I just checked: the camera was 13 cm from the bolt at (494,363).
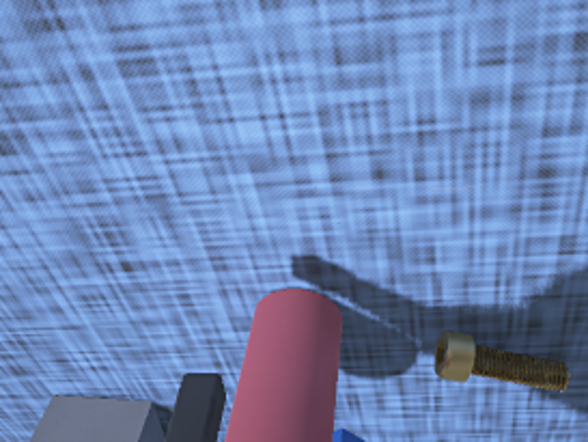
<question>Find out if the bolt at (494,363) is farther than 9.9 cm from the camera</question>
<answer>yep</answer>
